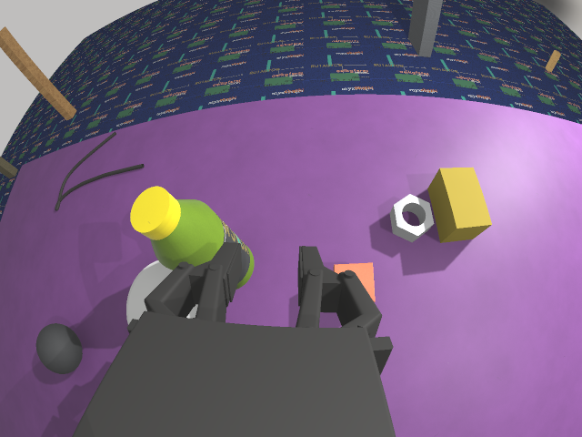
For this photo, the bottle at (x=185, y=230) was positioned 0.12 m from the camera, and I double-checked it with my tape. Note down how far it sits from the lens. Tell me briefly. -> According to the information above, 0.12 m.
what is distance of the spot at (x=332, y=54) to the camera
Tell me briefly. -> It's 1.13 m away.
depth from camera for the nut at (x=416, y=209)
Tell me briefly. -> That's 0.193 m.
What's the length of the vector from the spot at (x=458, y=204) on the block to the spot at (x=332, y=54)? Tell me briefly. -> I get 1.265 m.
